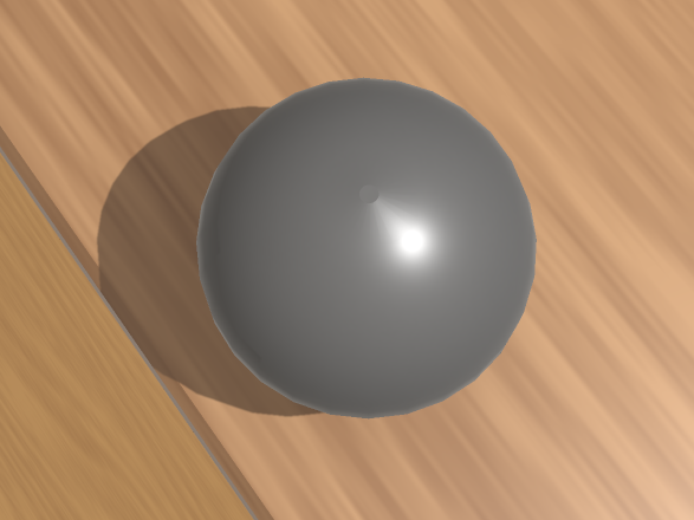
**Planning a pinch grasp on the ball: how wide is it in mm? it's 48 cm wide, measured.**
48 cm can't be right. It looks like about 48 millimetres.

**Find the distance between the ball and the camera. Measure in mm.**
about 201 millimetres

